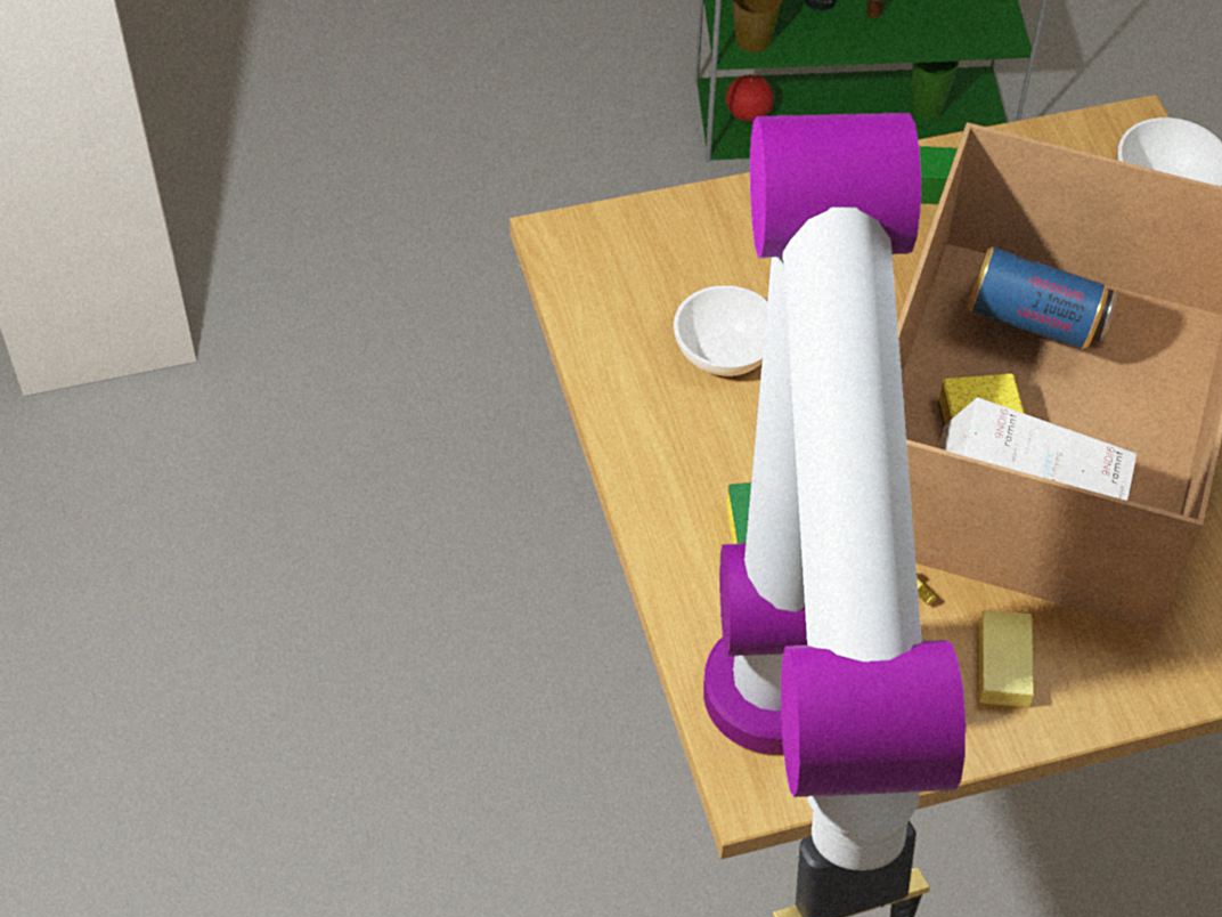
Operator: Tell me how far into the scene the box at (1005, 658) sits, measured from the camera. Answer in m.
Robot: 1.91 m
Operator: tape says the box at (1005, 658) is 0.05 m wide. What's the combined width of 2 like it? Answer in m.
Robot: 0.1 m
